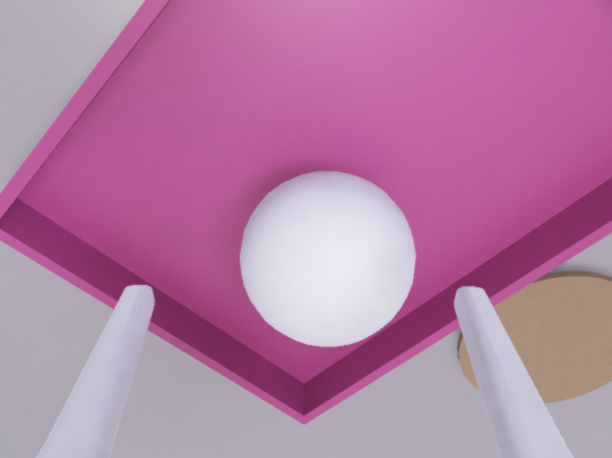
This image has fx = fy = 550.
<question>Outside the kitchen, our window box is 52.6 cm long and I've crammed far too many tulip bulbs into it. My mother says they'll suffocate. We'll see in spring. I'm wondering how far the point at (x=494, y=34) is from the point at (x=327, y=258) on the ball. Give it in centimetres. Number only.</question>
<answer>10.1</answer>
